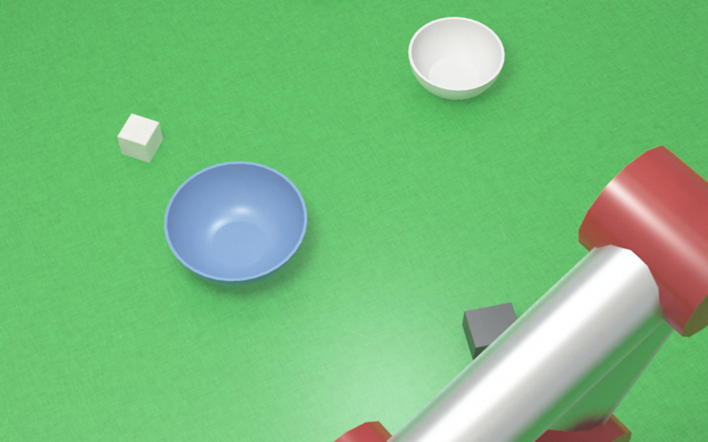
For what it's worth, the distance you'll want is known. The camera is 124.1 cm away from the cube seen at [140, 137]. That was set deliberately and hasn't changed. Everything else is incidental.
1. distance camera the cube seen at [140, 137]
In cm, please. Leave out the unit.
124.1
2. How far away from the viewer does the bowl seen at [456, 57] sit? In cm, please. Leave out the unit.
133.4
